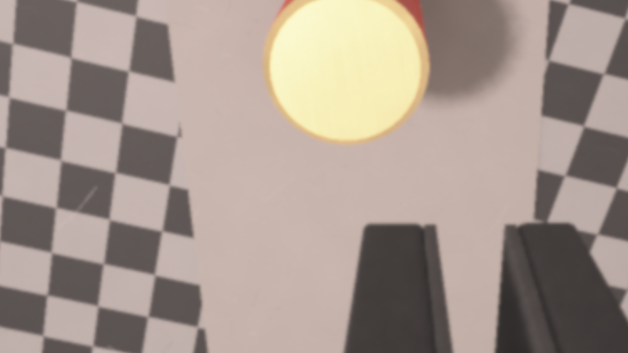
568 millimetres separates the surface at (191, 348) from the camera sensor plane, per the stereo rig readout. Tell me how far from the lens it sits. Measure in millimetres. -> 568 mm.
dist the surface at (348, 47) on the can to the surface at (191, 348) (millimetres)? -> 291 mm.
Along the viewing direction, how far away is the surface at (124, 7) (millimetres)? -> 472 mm.
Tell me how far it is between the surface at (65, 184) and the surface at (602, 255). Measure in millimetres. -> 341 mm.
